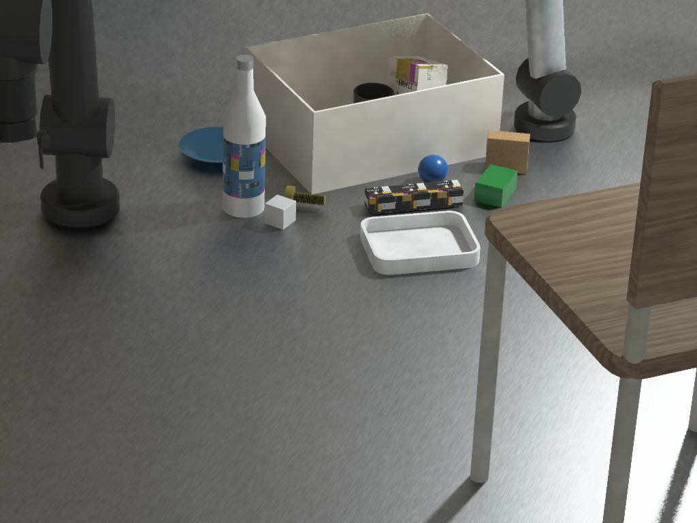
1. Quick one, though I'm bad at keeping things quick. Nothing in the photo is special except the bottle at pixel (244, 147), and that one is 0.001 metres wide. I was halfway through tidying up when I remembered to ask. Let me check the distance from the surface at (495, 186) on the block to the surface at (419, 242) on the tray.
0.21 metres or so.
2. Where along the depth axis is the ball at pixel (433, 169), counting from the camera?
3.96 metres from the camera.
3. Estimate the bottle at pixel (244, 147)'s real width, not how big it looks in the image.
0.001 metres can't be right. It looks like about 0.07 metres.
